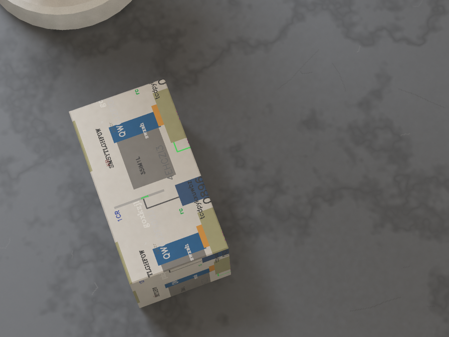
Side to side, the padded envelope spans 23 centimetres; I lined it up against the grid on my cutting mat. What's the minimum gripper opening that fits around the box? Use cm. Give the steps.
Depth ≈ 86.6 cm
Opposite edges: (103, 210), (200, 175)
Apparent size = sqrt((200 - 103)^2 + (210 - 175)^2) = 103 px
Focal length ≈ 1360 px
Actual size = depth * apparent size / focal length = 86.6 * 103 / 1360 = 6.6 cm
